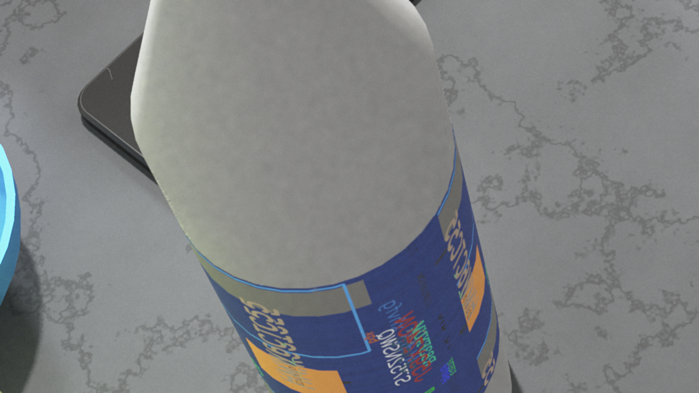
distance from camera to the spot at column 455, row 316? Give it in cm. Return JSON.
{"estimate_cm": 46.8}

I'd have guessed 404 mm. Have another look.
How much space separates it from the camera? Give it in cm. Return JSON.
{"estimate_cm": 46.8}

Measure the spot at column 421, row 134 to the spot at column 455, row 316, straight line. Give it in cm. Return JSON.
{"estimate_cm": 8.6}

